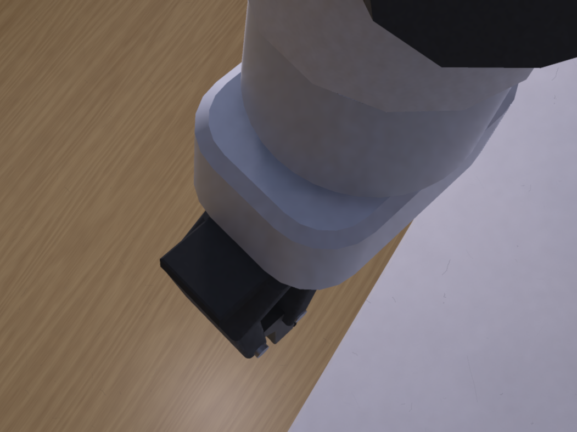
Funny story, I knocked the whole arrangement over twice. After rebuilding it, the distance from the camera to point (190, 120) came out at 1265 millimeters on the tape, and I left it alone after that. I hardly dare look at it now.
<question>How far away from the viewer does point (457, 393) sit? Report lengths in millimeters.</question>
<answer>522 millimeters</answer>
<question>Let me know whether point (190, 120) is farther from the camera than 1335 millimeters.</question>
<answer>No</answer>
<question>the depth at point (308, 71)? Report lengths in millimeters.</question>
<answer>140 millimeters</answer>
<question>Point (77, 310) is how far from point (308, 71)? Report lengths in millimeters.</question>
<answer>1049 millimeters</answer>
